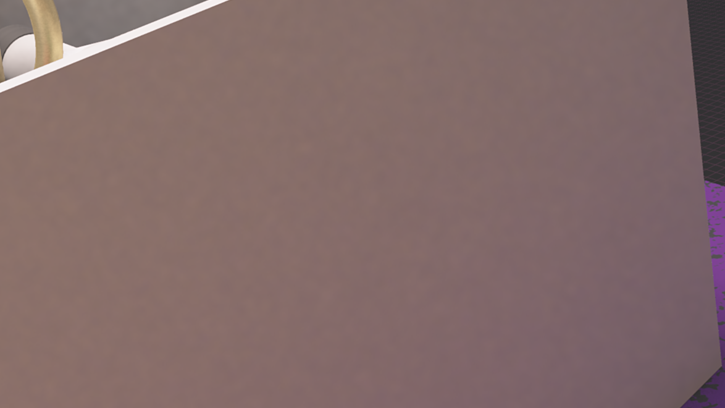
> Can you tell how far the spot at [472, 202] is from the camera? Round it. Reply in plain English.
The camera is separated from the spot at [472, 202] by 32 centimetres.
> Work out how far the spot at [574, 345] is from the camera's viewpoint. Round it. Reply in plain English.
Measured from the camera, the spot at [574, 345] is 36 centimetres away.
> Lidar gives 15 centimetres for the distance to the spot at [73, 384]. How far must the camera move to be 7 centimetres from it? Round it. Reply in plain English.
Going by the figure you gave, it's 8 centimetres.
